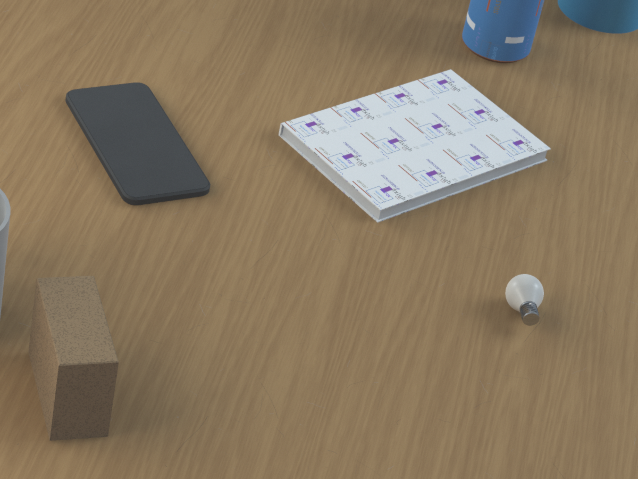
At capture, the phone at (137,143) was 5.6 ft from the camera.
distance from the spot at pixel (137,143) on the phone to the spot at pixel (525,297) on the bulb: 1.1 ft
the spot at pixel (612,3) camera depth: 6.5 ft
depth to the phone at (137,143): 5.6 ft
